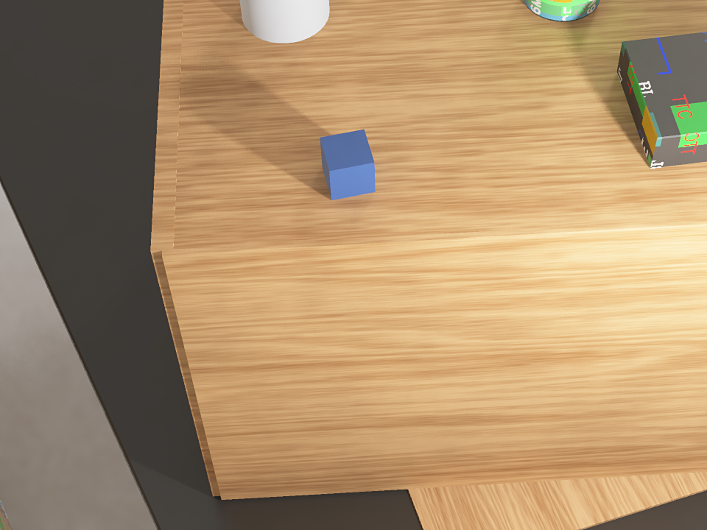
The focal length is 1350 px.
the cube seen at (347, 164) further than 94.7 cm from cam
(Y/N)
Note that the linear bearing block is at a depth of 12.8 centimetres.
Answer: N
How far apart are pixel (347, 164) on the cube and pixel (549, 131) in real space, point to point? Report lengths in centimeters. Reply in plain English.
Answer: Somewhere around 13.7 cm.
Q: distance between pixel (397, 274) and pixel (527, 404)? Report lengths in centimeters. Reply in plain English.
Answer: About 19 cm.
